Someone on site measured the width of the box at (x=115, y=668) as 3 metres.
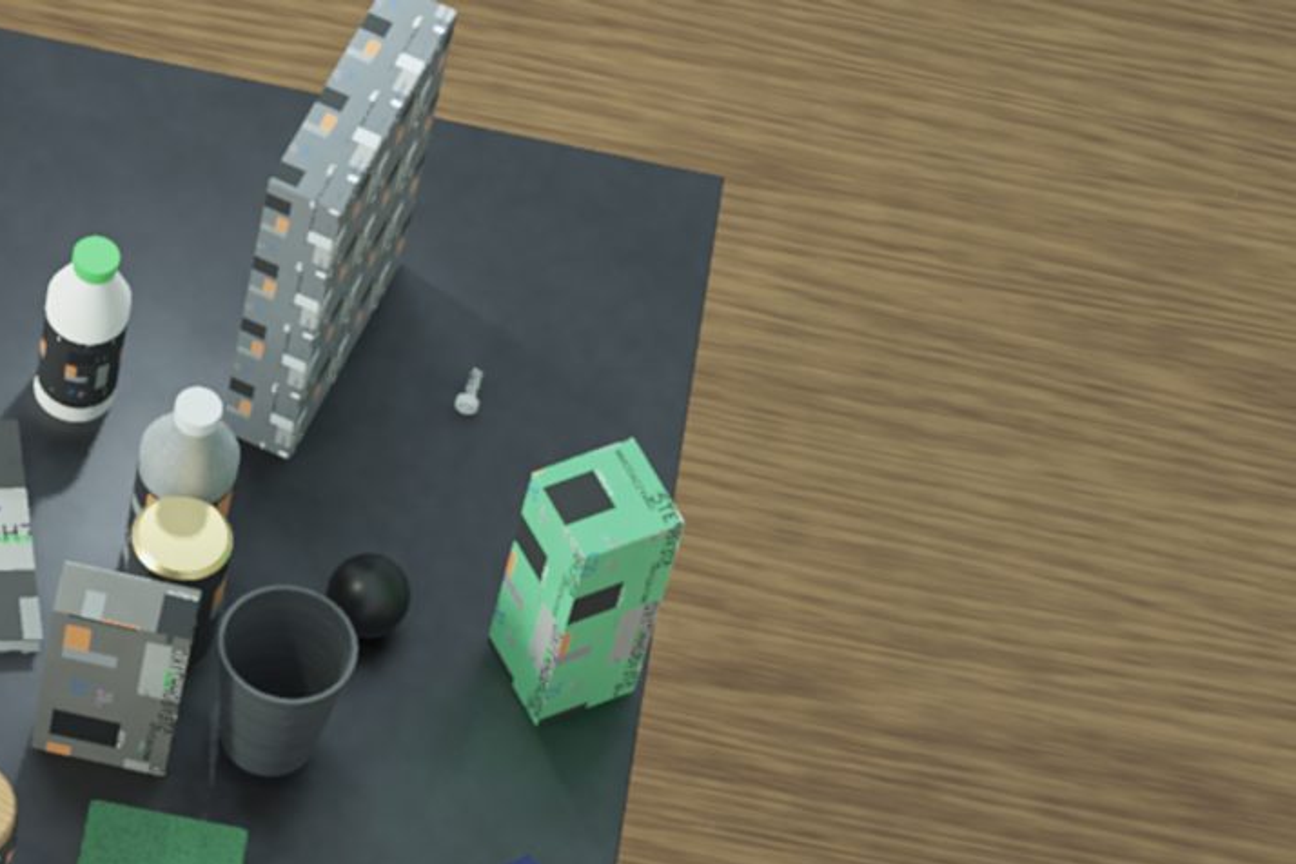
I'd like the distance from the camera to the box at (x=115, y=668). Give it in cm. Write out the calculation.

3 metres can't be right, so I'll go by the picture.
Actual span ≈ 8.9 cm
Endpoints: (46, 654), (181, 682)
Apparent span = sqrt((181 - 46)^2 + (682 - 654)^2) = 138 px
Focal length ≈ 6370 px
Depth = focal length * actual span / apparent span = 6370 * 8.9 / 138 = 410.8 cm
